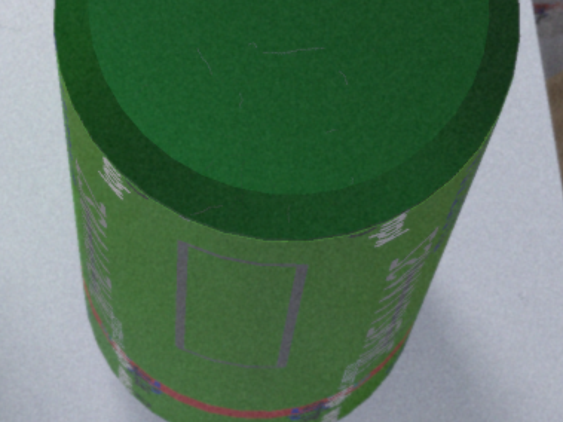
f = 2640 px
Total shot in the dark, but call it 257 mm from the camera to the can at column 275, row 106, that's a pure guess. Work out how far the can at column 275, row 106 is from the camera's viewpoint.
Roughly 292 mm from the viewpoint.
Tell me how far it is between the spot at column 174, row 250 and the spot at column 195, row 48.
I'd say 28 mm.
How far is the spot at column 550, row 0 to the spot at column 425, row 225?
Looks like 358 mm.
